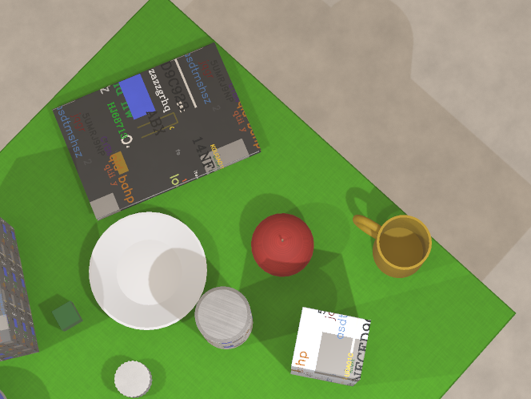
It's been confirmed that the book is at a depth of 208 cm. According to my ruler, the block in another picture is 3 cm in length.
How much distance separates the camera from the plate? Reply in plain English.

It's 205 cm away.

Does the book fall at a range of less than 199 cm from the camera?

No.

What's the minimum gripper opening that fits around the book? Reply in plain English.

17 cm

